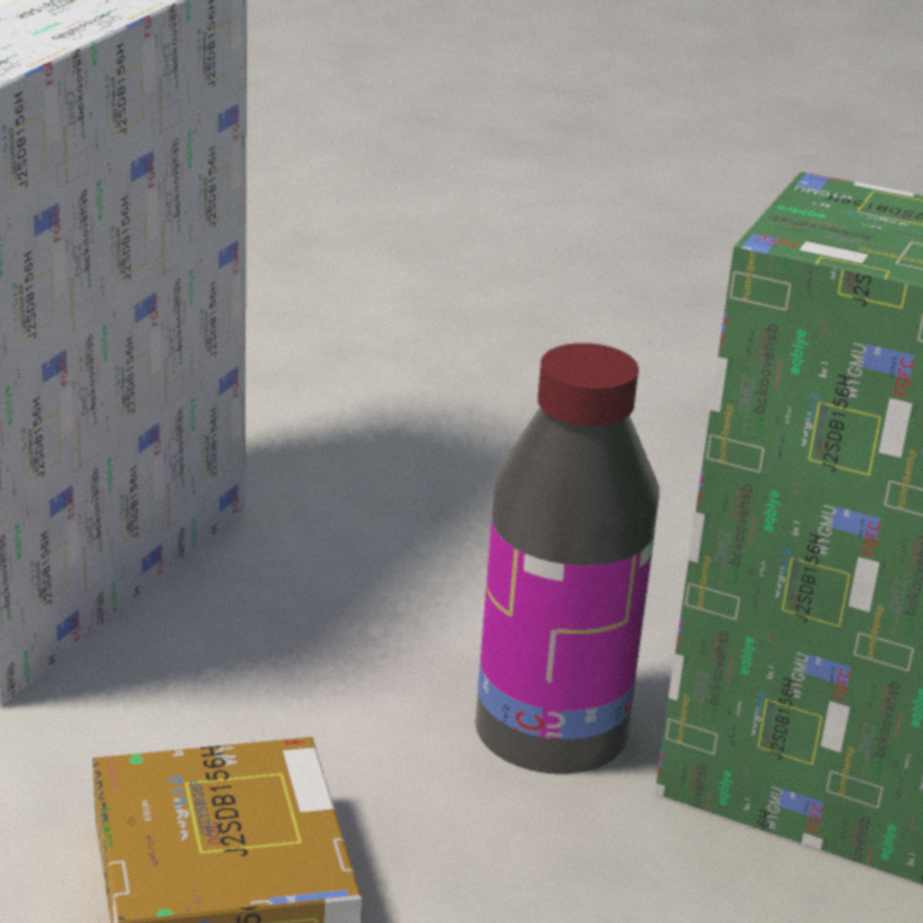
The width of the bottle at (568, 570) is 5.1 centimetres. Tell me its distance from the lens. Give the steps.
Actual span ≈ 5.1 cm (from the question)
Edges: (488, 551), (649, 565)
Span in the image = sqrt((649 - 488)^2 + (565 - 551)^2) = 162 px
Focal length ≈ 2050 px
Distance from the camera = focal length * actual span / span in the image = 2050 * 5.1 / 162 = 64.5 cm
